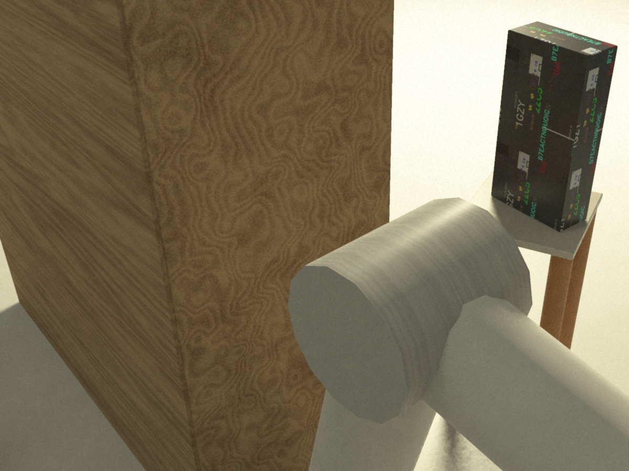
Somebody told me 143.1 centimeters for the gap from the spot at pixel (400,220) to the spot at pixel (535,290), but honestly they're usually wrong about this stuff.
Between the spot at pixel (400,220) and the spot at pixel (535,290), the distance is 71.1 centimeters.
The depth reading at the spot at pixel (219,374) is 63.4 centimeters.
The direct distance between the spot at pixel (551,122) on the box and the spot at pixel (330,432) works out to 38.7 centimeters.
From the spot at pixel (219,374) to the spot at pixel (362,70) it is 26.7 centimeters.
